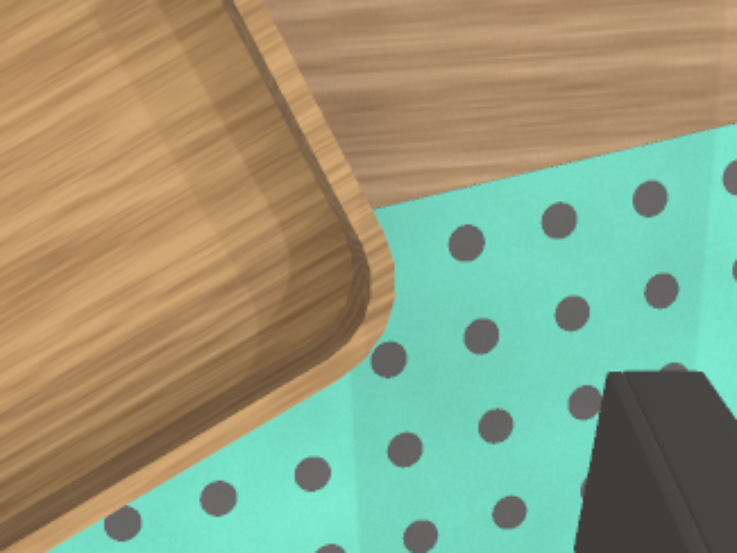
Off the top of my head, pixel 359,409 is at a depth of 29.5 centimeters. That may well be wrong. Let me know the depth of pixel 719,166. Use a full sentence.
The z-distance from the camera to pixel 719,166 is 27.2 centimeters.

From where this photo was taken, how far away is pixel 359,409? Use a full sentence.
The camera sees pixel 359,409 at a depth of 26.2 centimeters.

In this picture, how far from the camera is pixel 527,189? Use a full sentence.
The camera is separated from pixel 527,189 by 26.2 centimeters.

